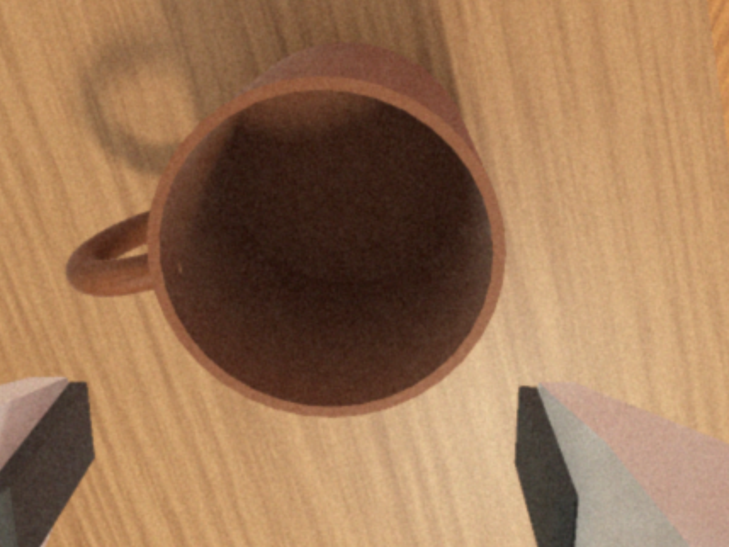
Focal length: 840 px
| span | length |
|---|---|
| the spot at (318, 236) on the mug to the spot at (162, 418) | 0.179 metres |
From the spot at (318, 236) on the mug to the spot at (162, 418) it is 0.179 metres.
